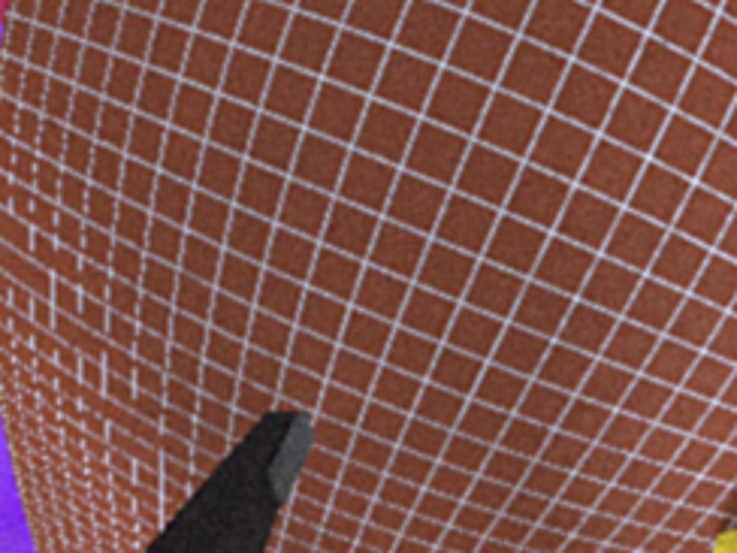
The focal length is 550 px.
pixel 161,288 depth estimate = 13.7 cm.
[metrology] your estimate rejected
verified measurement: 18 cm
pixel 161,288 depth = 18 cm.
